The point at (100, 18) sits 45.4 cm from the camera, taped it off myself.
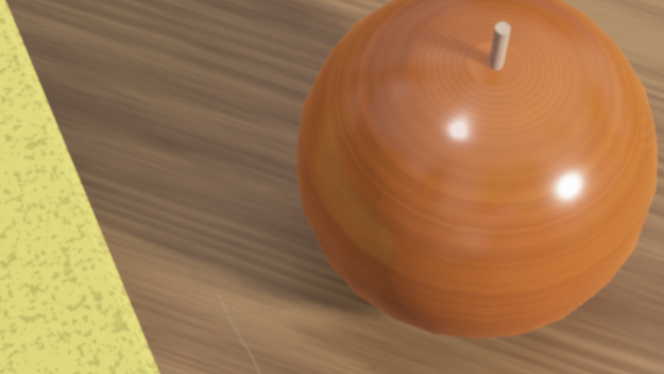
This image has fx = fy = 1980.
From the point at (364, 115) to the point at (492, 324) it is 4.8 cm.
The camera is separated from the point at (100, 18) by 45.4 cm.
